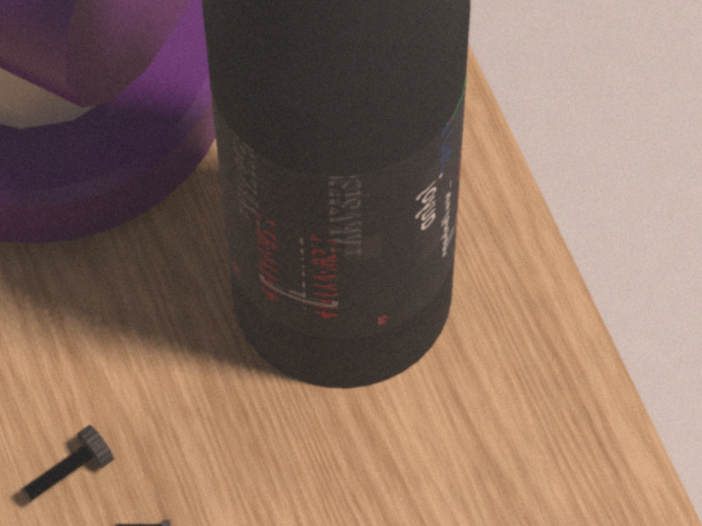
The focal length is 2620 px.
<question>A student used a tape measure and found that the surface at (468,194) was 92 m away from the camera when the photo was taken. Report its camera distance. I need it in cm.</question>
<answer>92 m can't be right. It looks like about 92.2 centimetres.</answer>
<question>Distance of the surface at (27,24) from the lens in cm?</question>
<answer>About 79.3 centimetres.</answer>
